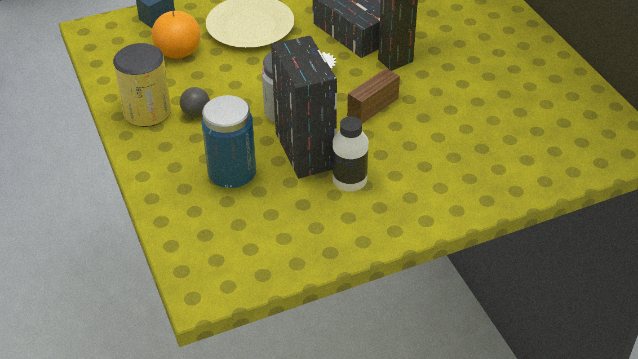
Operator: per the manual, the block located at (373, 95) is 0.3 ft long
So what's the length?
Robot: 0.3 ft
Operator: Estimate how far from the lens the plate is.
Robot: 4.9 ft
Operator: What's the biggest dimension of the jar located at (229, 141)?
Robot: 0.4 ft
